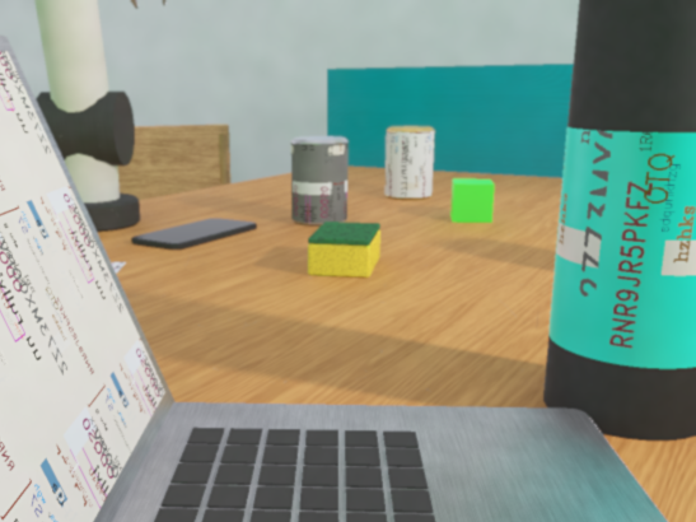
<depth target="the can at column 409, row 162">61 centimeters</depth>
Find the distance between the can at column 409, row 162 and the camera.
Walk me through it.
Depth ≈ 61.0 cm (as stated)
There's nothing to calculate: the depth is 61.0 cm.
